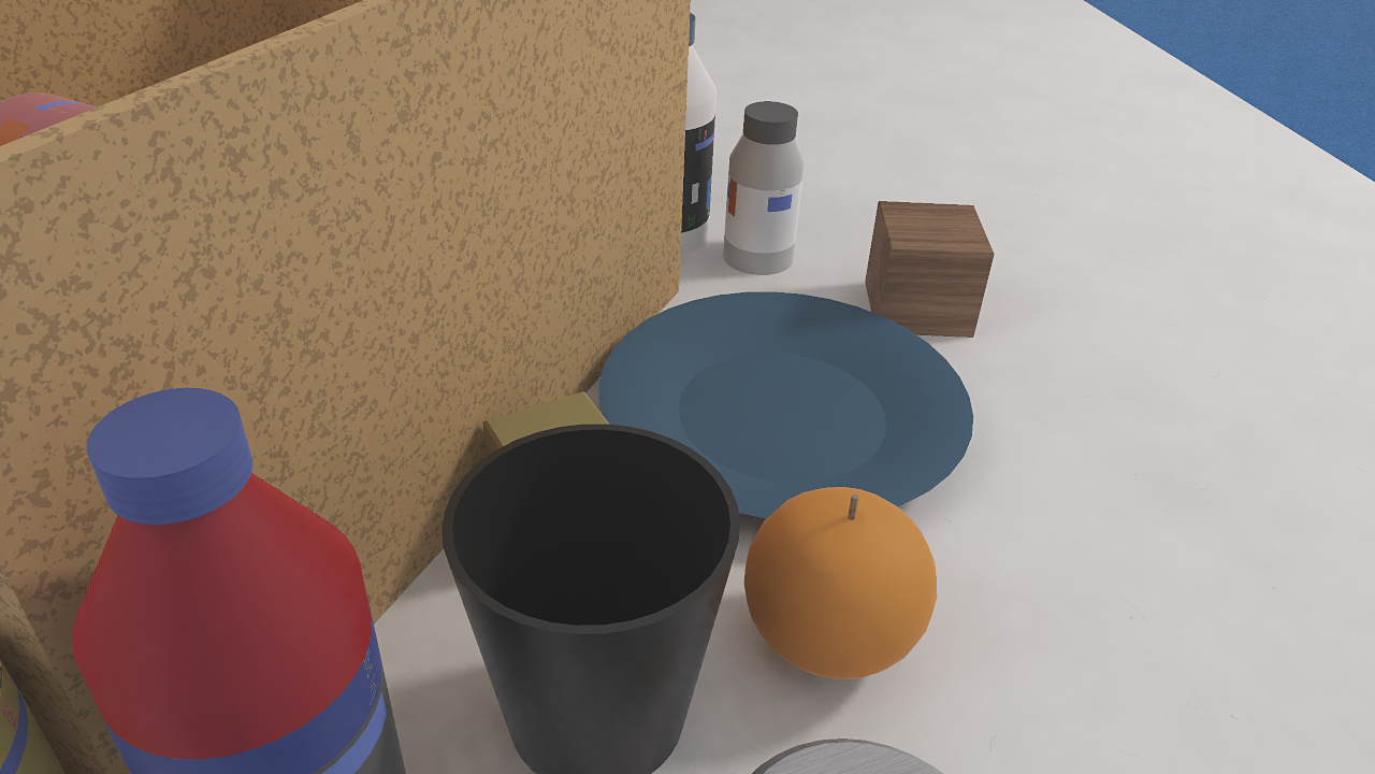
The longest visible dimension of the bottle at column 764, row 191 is 99 mm.
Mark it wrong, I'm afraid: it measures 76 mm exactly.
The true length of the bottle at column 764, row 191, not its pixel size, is 76 mm.
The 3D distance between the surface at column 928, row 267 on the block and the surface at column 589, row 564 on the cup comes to 206 mm.
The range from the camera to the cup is 286 mm.
